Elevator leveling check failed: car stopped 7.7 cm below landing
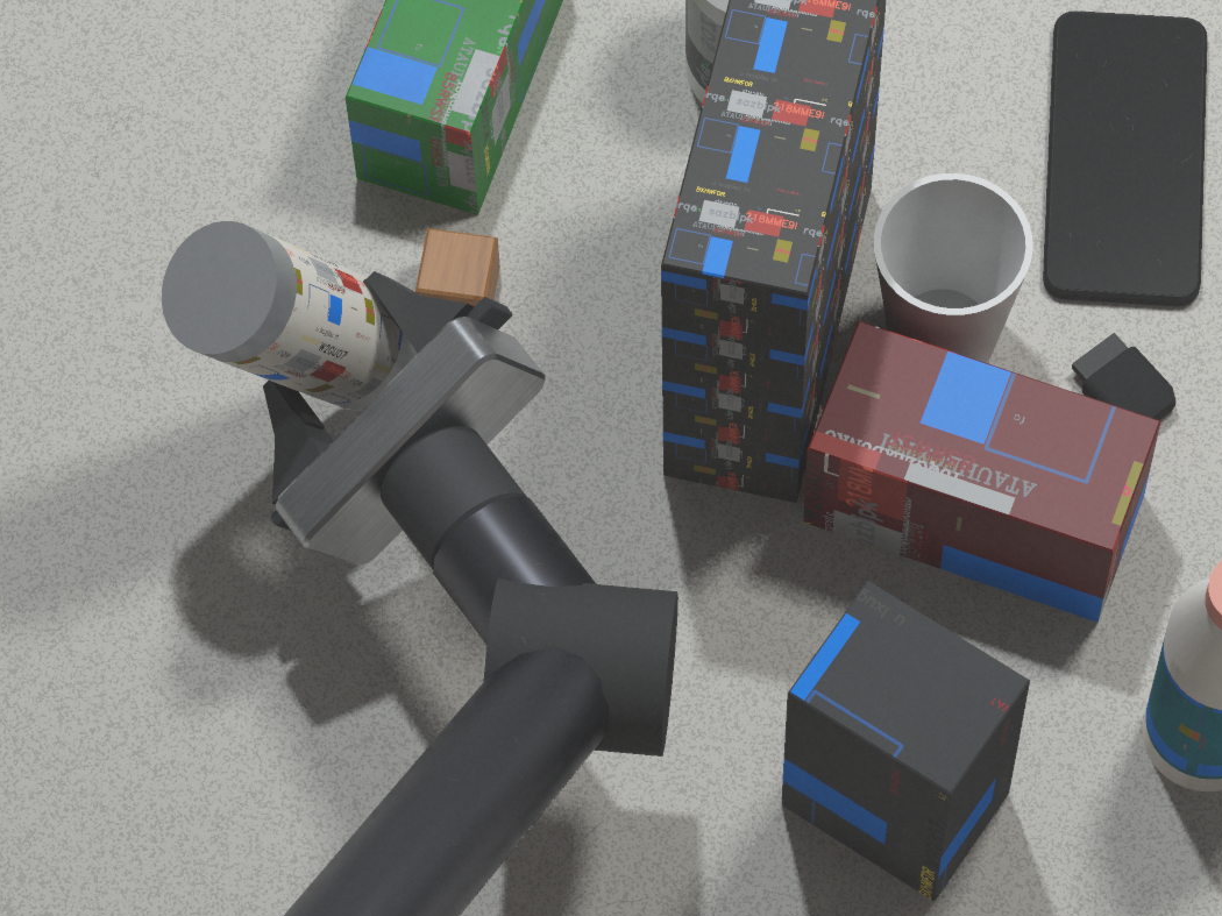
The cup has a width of 7 cm.
